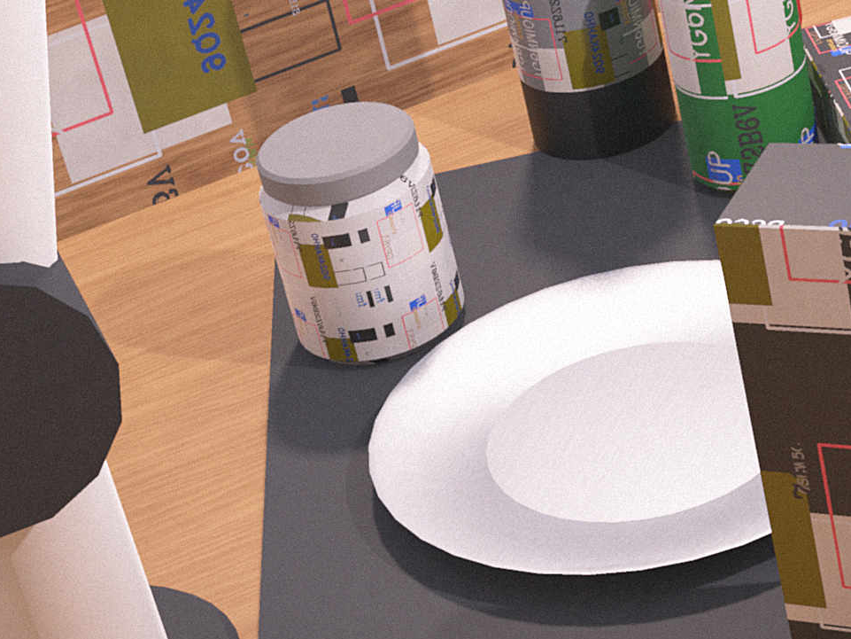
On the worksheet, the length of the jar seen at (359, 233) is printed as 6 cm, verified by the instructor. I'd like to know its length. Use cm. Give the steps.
Real span ~ 6.0 cm, as given
Answer: 6.0 cm
